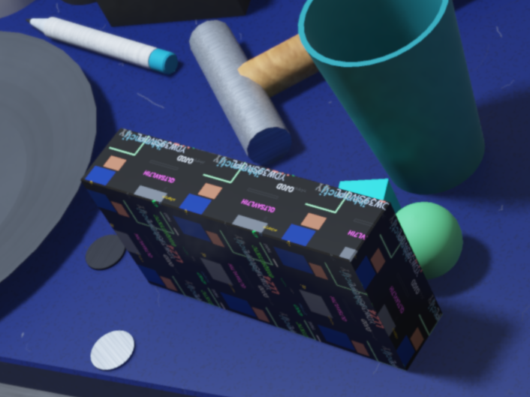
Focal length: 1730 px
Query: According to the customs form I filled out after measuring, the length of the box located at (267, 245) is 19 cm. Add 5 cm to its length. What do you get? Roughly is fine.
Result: That would be 24 cm.
